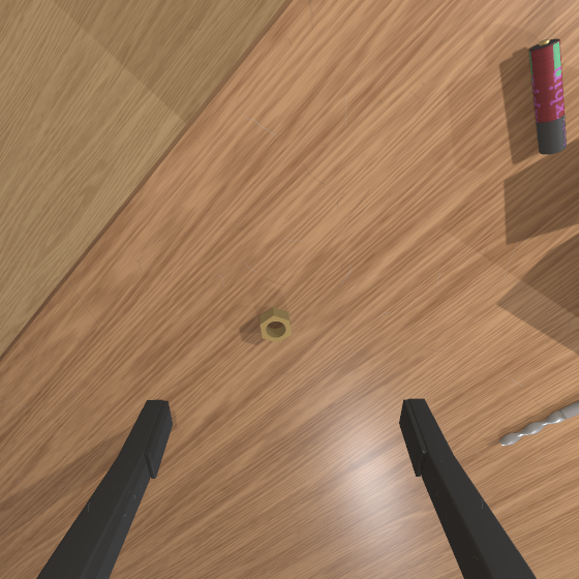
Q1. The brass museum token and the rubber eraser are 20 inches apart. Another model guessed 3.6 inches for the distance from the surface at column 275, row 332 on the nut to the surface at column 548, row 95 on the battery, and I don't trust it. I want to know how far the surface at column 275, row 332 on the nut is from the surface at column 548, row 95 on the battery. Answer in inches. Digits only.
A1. 6.5

